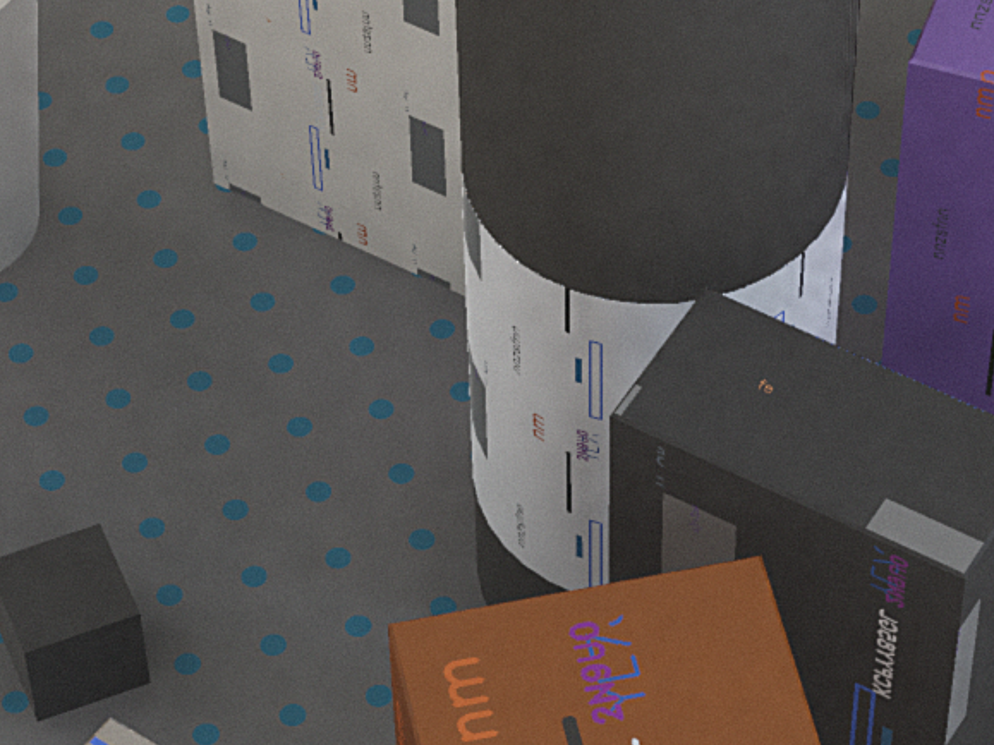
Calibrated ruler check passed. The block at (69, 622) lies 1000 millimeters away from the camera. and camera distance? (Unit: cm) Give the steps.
Distance ≈ 100.0 cm (from the question)
Answer: 100.0 cm
